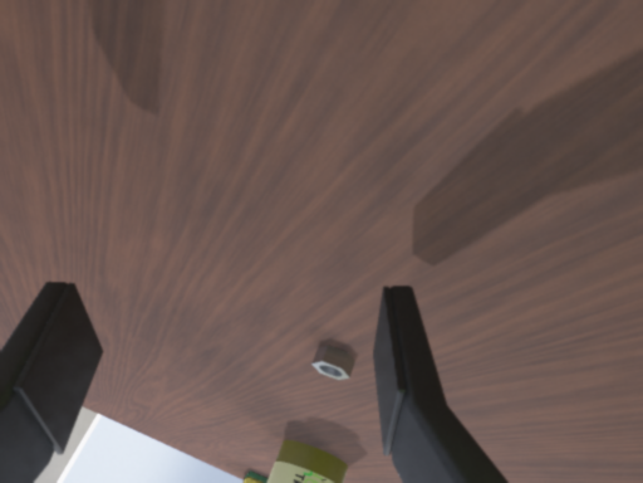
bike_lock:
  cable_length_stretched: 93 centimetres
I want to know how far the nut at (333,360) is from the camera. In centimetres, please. ~17.7 centimeters
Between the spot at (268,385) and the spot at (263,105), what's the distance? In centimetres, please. ~18.7 centimeters
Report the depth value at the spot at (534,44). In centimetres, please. ~6.8 centimeters
